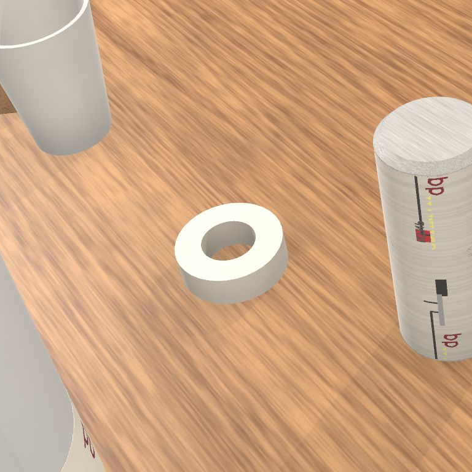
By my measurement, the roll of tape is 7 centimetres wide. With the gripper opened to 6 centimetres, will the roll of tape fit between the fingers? Nope.
